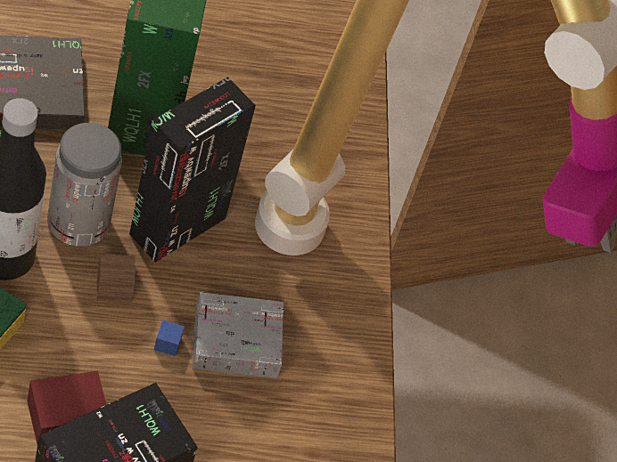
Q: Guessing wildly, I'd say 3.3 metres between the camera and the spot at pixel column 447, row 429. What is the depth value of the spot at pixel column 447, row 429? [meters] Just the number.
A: 2.86
